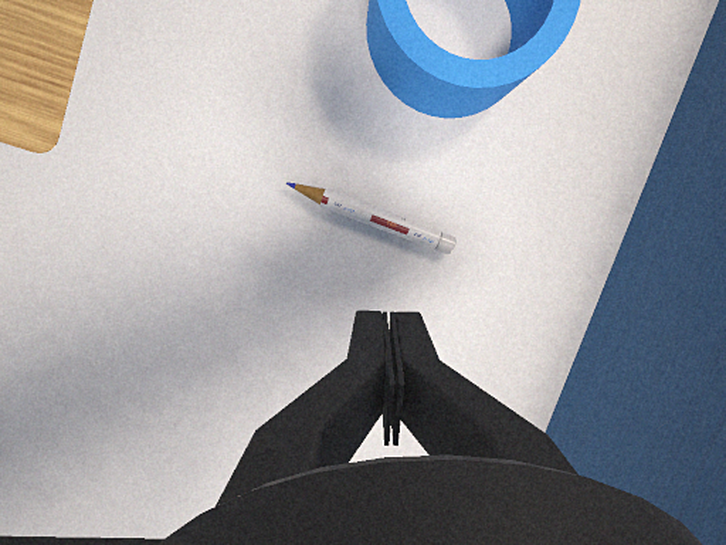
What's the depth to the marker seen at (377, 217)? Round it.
22cm

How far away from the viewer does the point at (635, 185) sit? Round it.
24cm

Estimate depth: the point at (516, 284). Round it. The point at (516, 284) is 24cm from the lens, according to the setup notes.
24cm

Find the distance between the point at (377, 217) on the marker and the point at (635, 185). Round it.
17cm

